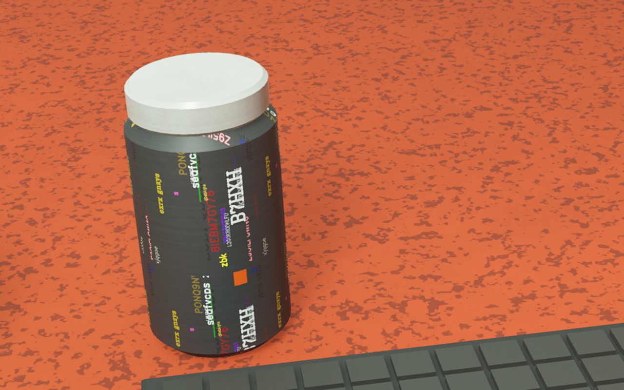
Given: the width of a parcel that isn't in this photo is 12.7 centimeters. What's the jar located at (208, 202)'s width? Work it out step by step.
Depth ≈ 52.4 cm
Edge pixels: (135, 214), (283, 196)
Span in pixels = √((283 - 135)² + (214 - 196)²) = 149 px
Focal length ≈ 1210 px
Real span = depth · span in pixels / focal length = 52.4 · 149 / 1210 = 6.5 cm
